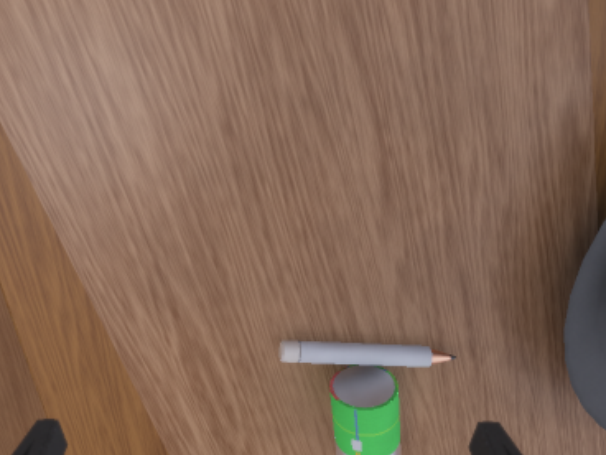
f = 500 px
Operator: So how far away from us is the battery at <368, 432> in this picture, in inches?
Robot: 9.5
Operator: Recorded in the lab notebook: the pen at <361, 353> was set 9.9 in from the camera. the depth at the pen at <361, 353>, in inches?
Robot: 9.9
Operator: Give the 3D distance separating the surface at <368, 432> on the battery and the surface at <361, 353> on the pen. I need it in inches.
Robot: 1.4
